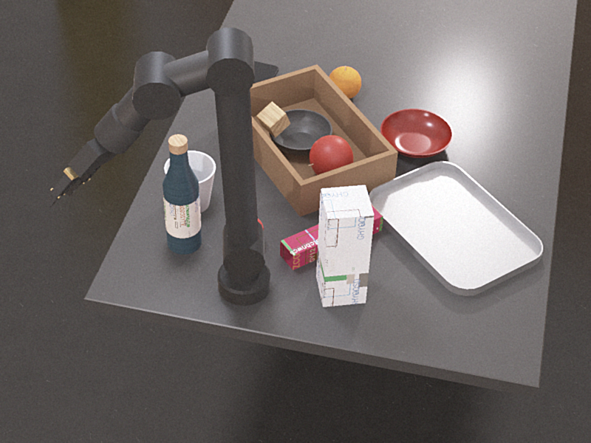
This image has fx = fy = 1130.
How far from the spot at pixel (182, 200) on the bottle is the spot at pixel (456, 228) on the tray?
50cm
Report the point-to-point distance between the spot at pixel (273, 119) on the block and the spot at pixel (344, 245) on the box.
41cm
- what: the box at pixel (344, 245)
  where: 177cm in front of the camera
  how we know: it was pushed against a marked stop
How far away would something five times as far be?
885cm
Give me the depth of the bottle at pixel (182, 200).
186cm
